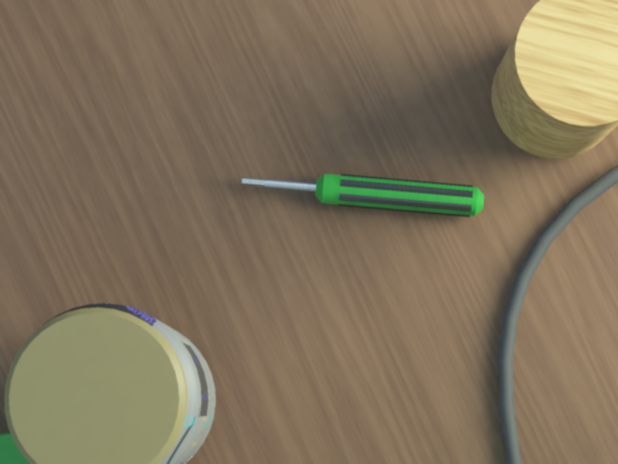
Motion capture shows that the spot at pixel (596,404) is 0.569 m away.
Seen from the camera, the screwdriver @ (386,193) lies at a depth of 0.566 m.
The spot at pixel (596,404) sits 0.569 m from the camera.
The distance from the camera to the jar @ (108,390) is 0.456 m.
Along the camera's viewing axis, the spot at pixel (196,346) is 0.571 m out.
